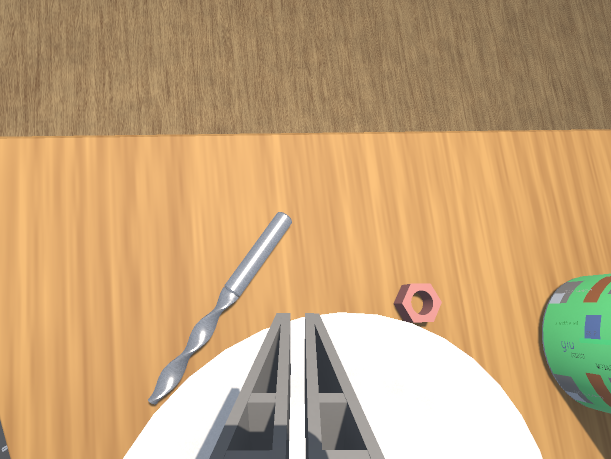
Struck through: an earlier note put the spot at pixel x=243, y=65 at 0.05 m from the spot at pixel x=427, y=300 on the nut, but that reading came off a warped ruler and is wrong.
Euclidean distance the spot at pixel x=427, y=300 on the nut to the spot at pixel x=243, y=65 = 1.21 m
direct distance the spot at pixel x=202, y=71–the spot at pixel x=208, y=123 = 0.17 m
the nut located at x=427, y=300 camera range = 0.21 m
